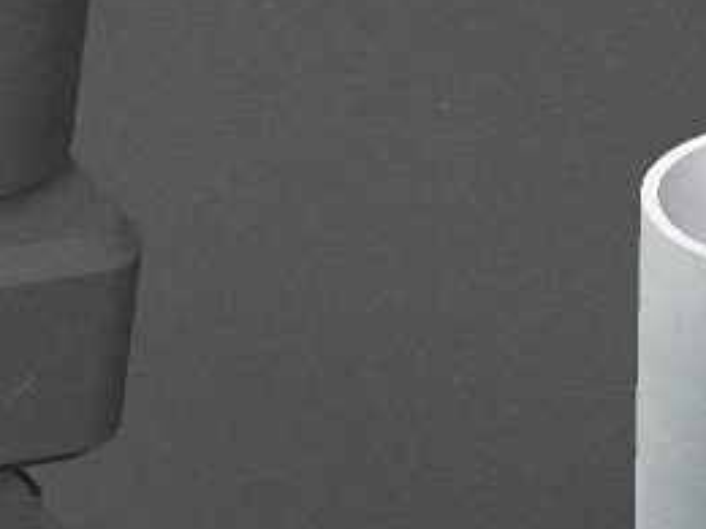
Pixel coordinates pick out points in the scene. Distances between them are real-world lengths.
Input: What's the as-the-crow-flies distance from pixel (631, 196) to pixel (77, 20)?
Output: 0.57 metres
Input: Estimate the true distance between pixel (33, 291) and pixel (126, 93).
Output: 0.611 metres
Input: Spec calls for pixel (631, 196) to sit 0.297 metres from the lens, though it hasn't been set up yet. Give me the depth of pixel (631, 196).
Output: 1.582 metres
